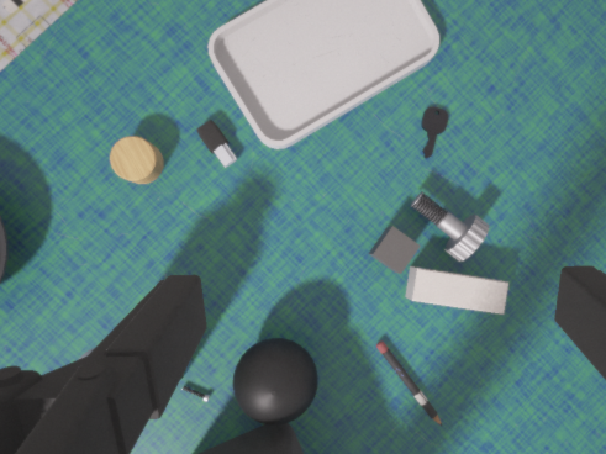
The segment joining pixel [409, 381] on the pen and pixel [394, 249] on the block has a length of 11.4 centimetres.
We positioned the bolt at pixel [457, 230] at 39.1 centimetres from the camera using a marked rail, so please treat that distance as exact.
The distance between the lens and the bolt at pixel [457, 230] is 39.1 centimetres.
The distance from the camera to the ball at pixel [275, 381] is 35 centimetres.
